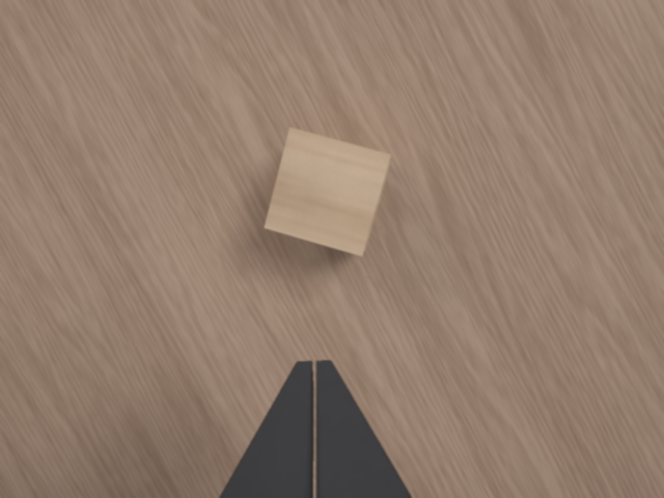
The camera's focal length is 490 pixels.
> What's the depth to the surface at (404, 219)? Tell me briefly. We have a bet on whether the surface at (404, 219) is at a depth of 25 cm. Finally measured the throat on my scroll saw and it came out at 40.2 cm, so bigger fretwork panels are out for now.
21.5 cm or so.
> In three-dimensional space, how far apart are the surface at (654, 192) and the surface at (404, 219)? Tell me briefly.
Roughly 10.3 cm in a straight line.
